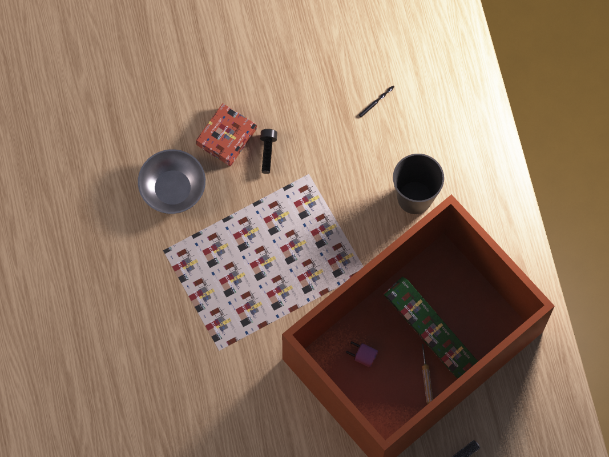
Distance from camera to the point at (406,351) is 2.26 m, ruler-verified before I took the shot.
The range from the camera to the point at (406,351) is 2.26 m.
